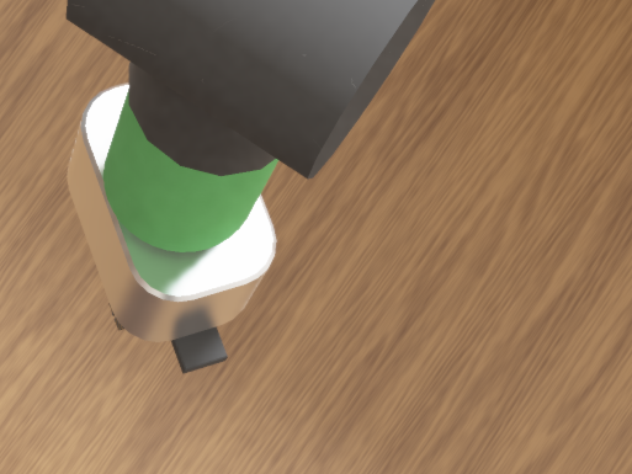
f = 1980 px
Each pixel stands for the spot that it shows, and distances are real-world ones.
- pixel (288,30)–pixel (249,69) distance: 0.6in
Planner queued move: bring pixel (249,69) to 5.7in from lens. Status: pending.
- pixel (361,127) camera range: 74.5in
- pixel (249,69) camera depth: 20.8in
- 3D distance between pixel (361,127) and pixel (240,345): 9.4in
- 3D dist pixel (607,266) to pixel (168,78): 53.9in
